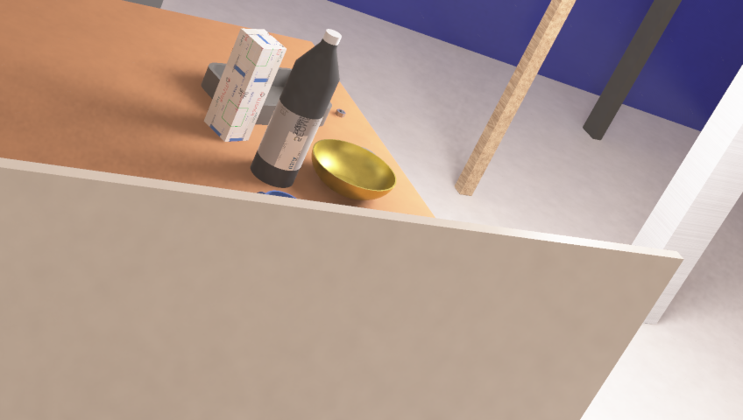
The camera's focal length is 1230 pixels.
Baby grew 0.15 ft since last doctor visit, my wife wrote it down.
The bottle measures 0.3 ft across.
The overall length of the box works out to 0.7 ft.
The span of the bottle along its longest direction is 1 ft.
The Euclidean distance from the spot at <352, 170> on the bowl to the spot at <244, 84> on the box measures 1 ft.
